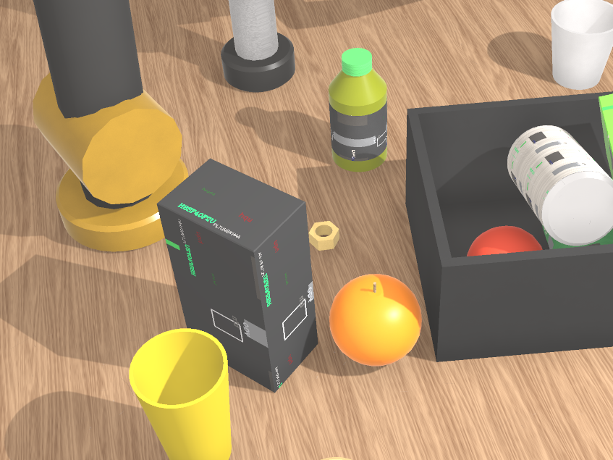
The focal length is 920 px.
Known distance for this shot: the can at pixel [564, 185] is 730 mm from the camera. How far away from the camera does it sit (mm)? It's 730 mm away.
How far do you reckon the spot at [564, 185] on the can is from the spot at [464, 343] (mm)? I get 156 mm.
